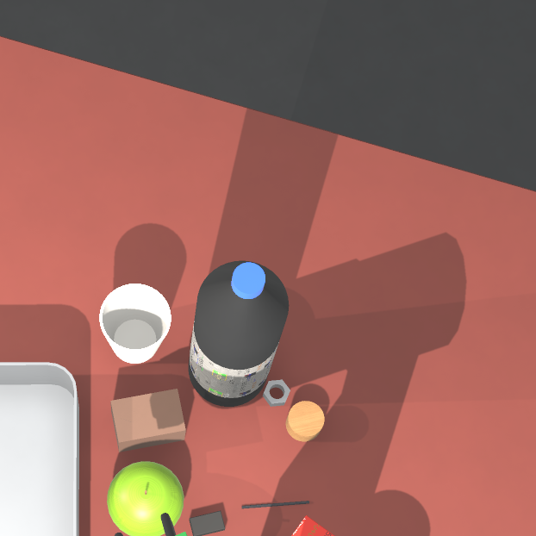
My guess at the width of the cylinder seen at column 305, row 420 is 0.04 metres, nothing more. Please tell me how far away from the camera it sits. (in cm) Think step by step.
Physical span ≈ 3.9 cm
Endpoints: (288, 413), (321, 429)
Apparent span = √((321 − 288)² + (429 − 413)²) = 37 px
Focal length ≈ 1530 px
Distance = focal length × physical span / apparent span = 1530 × 3.9 / 37 = 161.3 cm
